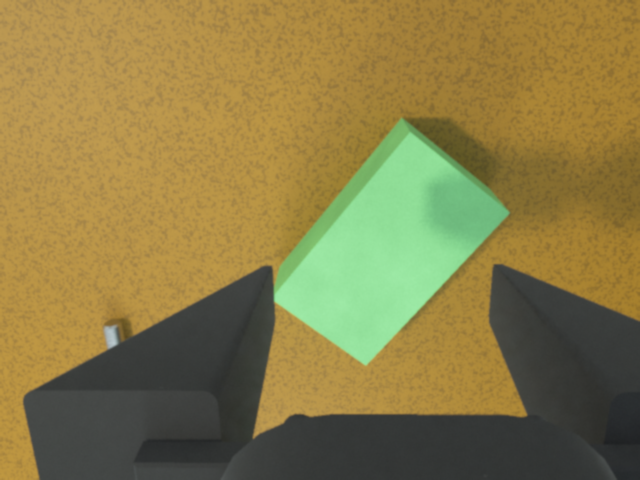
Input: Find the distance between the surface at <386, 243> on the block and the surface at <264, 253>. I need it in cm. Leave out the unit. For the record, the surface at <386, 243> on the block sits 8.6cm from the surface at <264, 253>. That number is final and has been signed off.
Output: 8.6
